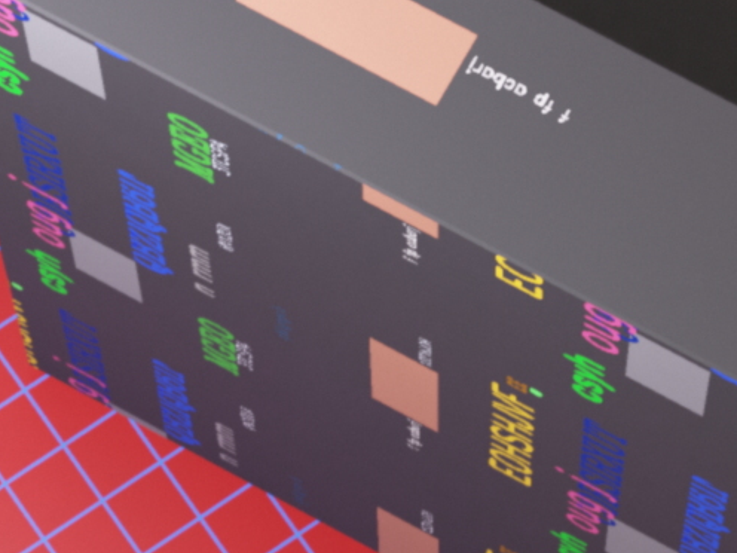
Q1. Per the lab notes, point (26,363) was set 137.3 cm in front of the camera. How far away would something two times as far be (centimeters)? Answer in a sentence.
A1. Going by the figure you gave, it's 274.6 cm.

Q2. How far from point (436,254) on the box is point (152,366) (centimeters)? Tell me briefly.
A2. Straight line: 22.5 cm.

